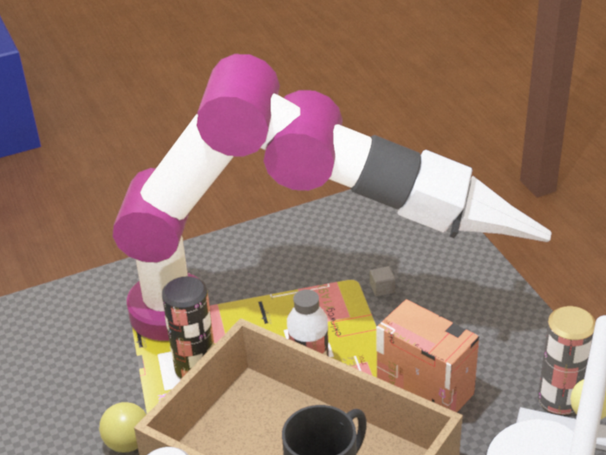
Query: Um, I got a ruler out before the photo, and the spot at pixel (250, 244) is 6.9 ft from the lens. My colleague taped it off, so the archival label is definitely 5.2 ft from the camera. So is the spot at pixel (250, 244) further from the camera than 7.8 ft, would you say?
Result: No
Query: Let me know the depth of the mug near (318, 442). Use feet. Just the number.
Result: 5.4
